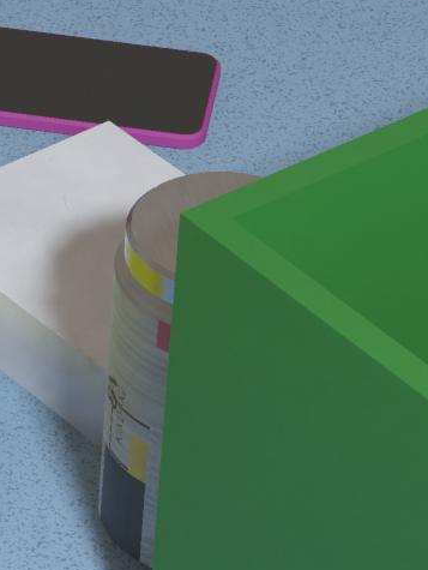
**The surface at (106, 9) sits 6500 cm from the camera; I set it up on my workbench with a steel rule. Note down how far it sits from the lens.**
It looks closer to 183 cm, so I'd double-check that 6500 cm.

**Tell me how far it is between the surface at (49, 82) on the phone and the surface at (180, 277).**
45 cm

